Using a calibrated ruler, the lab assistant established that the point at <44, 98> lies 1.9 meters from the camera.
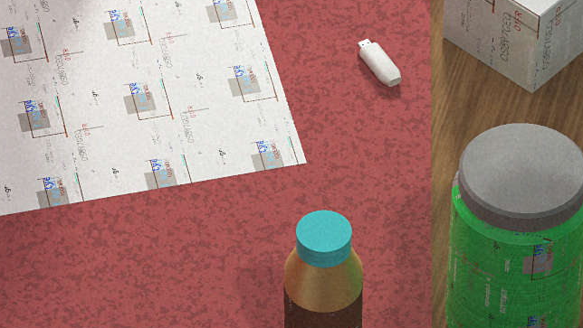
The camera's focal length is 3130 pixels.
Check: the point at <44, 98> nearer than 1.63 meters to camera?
nope
